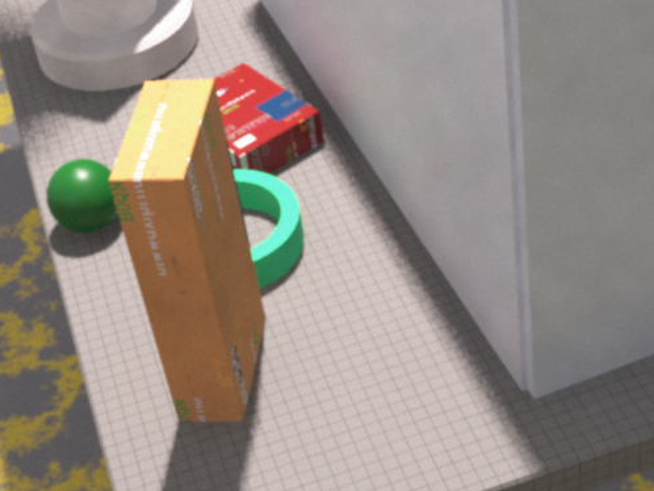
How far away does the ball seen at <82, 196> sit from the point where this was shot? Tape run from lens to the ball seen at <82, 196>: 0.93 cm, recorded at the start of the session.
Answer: Roughly 0.932 m. The 0.93 cm figure must have the wrong number or unit.
